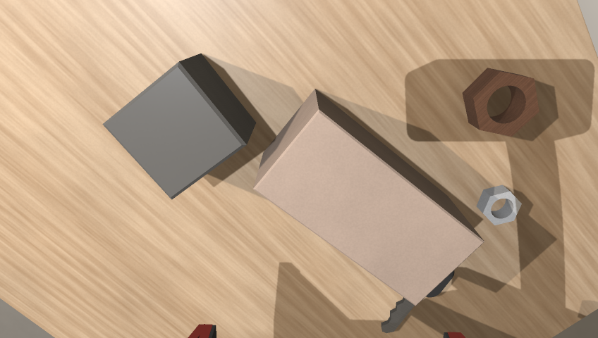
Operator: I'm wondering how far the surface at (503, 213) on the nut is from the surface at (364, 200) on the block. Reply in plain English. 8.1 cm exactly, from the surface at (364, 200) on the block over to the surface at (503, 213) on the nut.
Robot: It comes to 8.1 cm.
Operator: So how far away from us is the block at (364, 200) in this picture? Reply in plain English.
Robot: The depth is 14.6 cm.
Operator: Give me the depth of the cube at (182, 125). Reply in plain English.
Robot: 14.5 cm.
